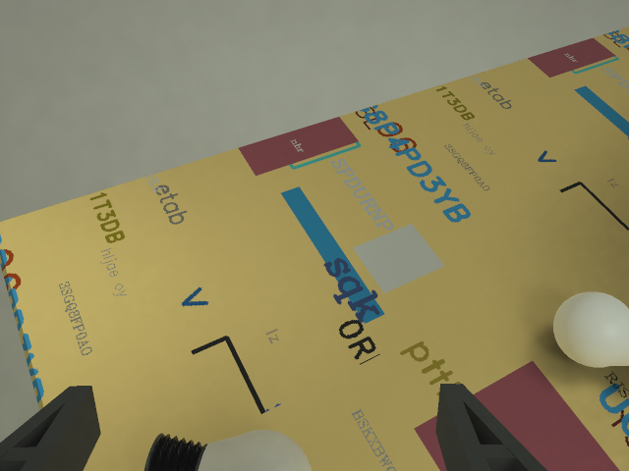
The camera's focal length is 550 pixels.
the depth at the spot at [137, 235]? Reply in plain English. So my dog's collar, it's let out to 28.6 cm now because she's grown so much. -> Its depth is about 25.6 cm.
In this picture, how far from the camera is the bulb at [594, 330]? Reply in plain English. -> The bulb at [594, 330] sits about 21.7 cm away.
